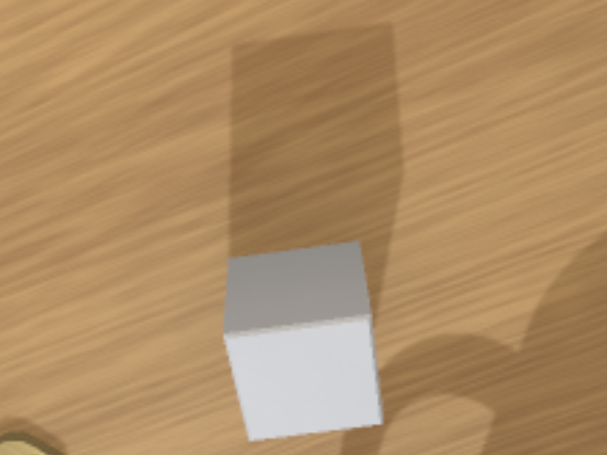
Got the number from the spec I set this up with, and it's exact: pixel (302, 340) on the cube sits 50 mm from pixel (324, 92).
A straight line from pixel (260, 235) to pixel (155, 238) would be 23 mm long.
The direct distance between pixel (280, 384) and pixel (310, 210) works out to 39 mm.
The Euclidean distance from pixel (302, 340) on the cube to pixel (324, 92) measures 50 mm.
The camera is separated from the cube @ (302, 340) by 171 mm.
